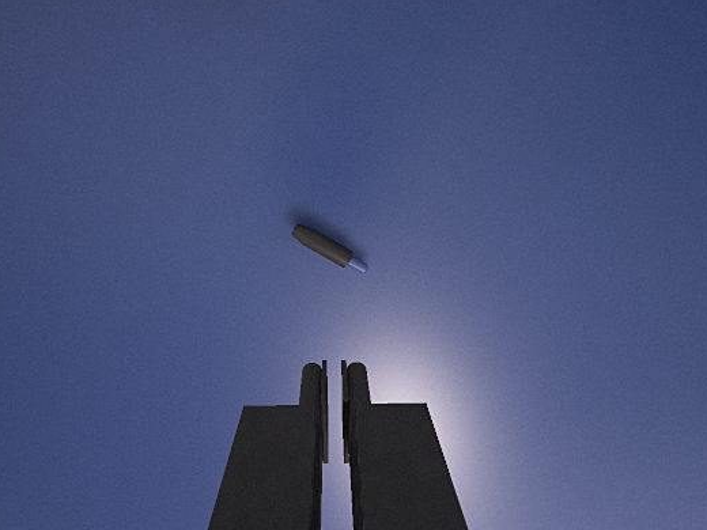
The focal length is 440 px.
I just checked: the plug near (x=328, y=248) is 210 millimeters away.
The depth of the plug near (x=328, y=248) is 210 millimeters.
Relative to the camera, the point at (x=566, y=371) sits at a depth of 255 millimeters.
